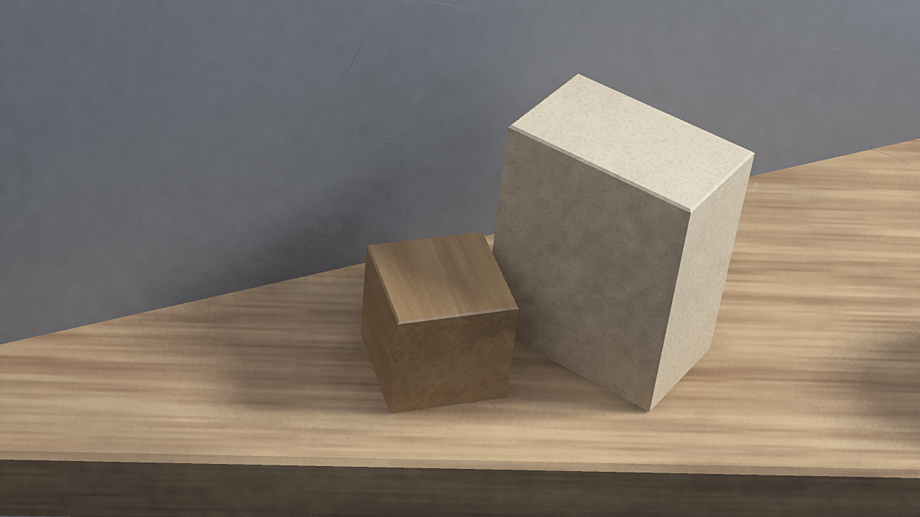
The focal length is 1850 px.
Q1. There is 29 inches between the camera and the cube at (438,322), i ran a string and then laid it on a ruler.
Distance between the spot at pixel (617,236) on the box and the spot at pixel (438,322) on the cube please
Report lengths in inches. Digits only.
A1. 3.1

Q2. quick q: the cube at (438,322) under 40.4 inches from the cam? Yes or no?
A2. Yes.

